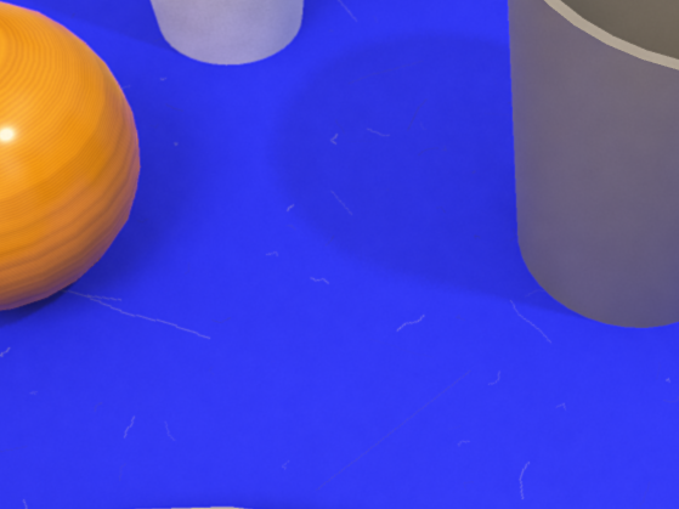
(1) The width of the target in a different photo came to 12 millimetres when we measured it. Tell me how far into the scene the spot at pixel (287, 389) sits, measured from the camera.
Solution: about 309 millimetres
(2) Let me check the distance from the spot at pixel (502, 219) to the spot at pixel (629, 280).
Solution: about 56 millimetres
